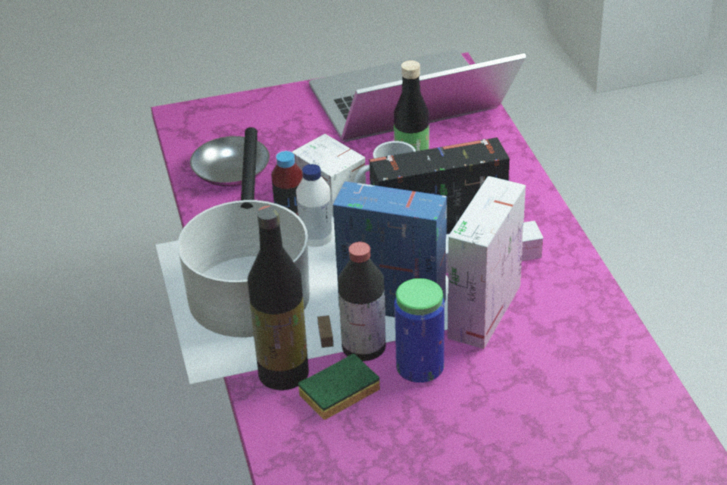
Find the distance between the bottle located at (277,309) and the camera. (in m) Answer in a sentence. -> The z-distance from the camera to the bottle located at (277,309) is 1.91 meters.
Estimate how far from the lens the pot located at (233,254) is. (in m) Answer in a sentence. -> In camera coordinates, the pot located at (233,254) has a depth of 2.24 meters.
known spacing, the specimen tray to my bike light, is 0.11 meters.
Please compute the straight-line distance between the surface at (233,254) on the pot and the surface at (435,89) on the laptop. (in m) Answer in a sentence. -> The 3D distance between the surface at (233,254) on the pot and the surface at (435,89) on the laptop comes to 0.47 meters.
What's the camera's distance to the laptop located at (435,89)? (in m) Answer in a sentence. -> Measured from the camera, the laptop located at (435,89) is 2.4 meters away.
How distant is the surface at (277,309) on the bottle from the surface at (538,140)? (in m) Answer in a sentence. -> In the real scene, the surface at (277,309) on the bottle and the surface at (538,140) are separated by 1.95 meters, point to point.
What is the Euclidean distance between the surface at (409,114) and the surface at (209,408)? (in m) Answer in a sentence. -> The 3D distance between the surface at (409,114) and the surface at (209,408) comes to 0.99 meters.
